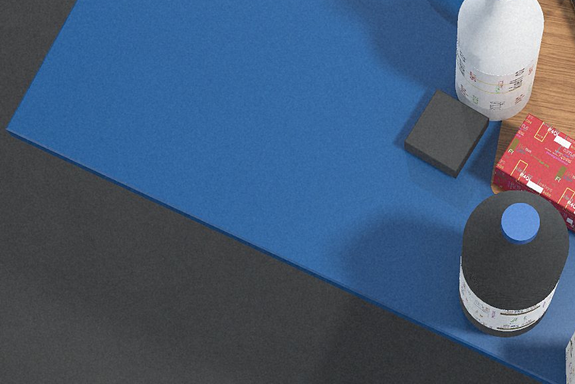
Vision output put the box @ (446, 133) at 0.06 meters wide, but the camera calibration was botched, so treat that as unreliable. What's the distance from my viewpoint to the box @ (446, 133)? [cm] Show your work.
Actual span ≈ 6.1 cm
Opposite edges: (419, 116), (472, 149)
Span in the image = √((472 - 419)² + (149 - 116)²) = 62 px
Focal length ≈ 1690 px
Depth = focal length · actual span / span in the image = 1690 · 6.1 / 62 = 166.3 cm
